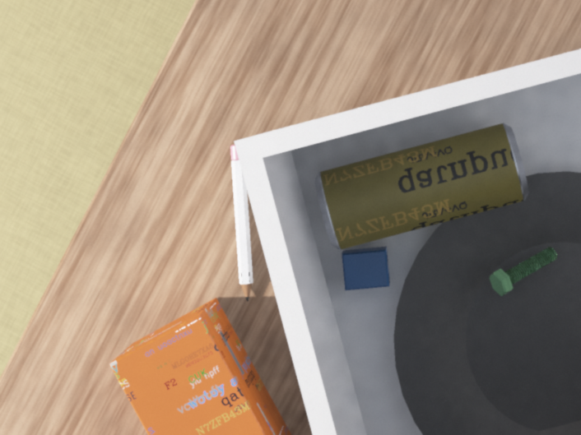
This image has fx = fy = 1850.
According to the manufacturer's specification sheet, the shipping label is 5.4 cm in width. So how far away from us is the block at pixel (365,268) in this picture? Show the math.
Actual span ≈ 3.0 cm
Opposite edges: (343, 270), (388, 266)
Span in the image = √((388 − 343)² + (270 − 266)²) = 45 px
Distance from the camera = focal length × actual span / span in the image = 1850 × 3.0 / 45 = 123.3 cm
